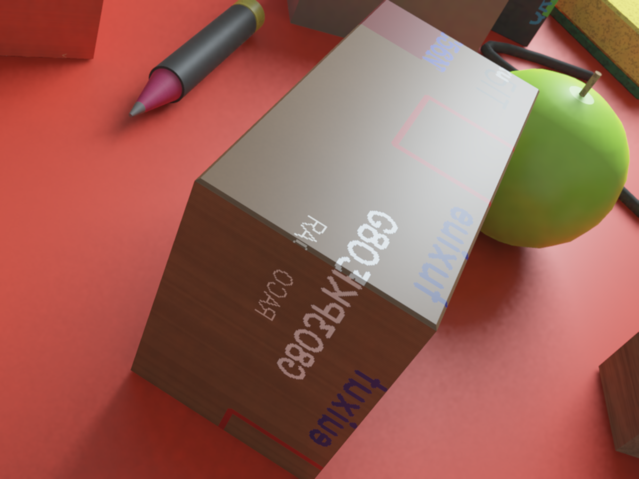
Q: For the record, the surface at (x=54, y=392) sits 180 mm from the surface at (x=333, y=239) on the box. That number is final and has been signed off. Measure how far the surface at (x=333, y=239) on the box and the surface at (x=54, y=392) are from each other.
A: 180 mm
